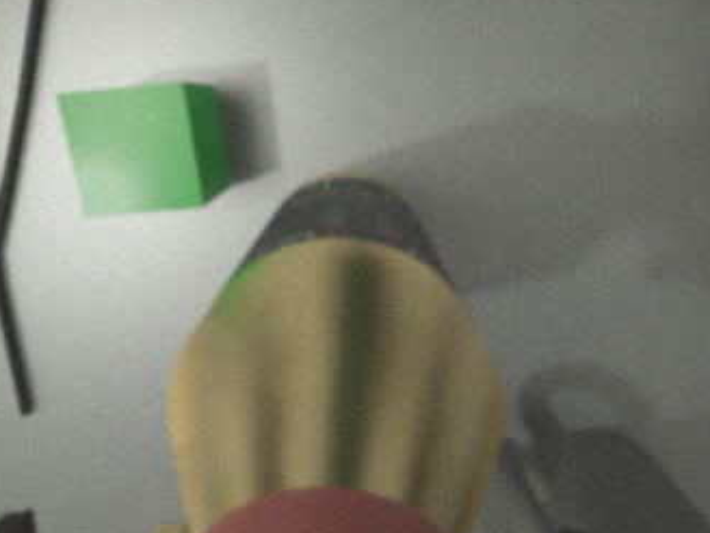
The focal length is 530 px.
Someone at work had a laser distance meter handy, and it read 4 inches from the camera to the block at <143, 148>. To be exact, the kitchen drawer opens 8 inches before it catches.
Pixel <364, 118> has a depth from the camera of 5 inches.
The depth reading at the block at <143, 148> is 4 inches.
